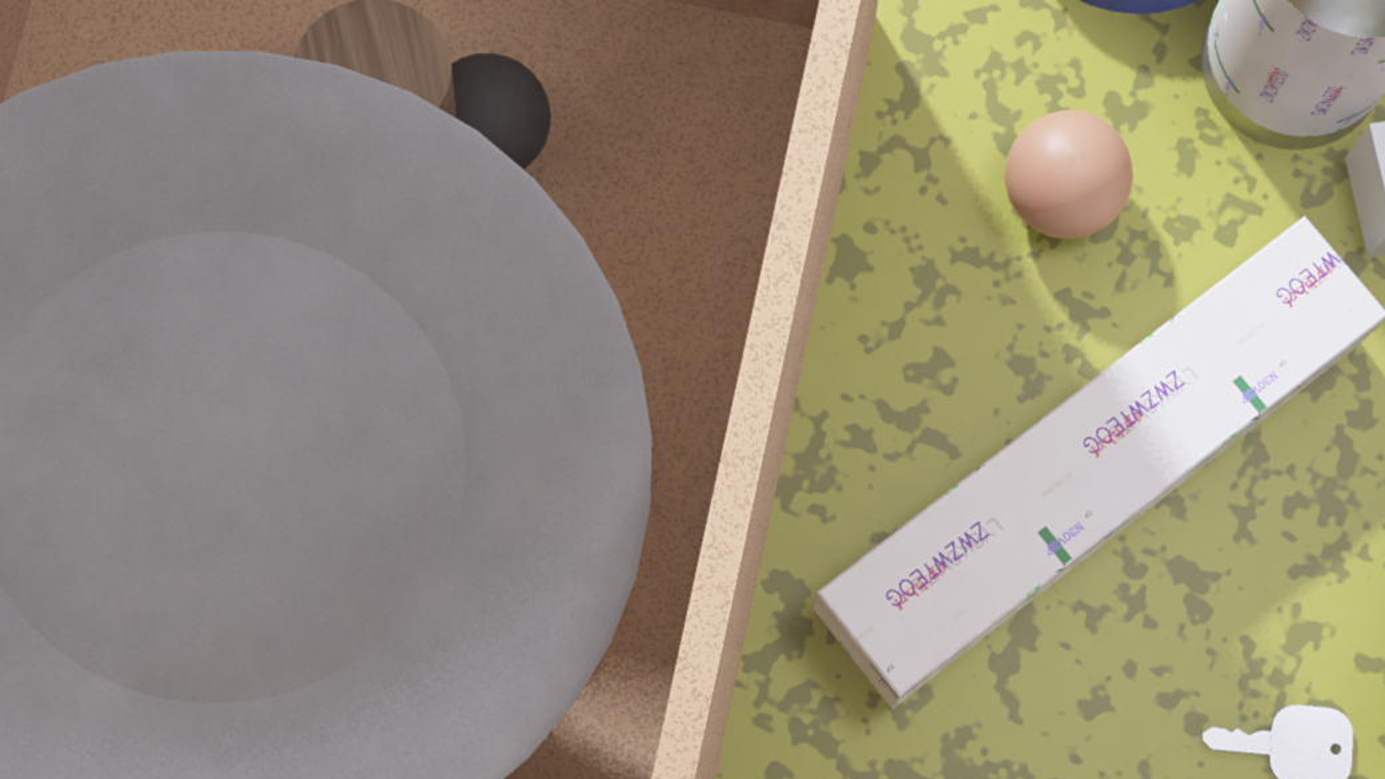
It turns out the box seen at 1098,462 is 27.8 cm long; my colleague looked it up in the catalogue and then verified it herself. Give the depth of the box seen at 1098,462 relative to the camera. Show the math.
Physical size ≈ 27.8 cm, as given
Edge pixels: (850, 654), (1347, 266)
Size in pixels = sqrt((1347 - 850)^2 + (654 - 266)^2) = 631 px
Focal length ≈ 2630 px
Depth = focal length * physical size / size in pixels = 2630 * 27.8 / 631 = 115.9 cm
